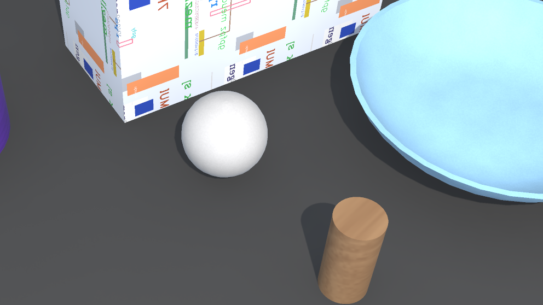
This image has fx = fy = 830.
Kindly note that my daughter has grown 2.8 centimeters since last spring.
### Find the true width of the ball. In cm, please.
3.8 centimeters

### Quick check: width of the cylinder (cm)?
2.1 centimeters

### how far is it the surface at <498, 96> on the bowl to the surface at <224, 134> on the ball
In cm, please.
16.2 centimeters

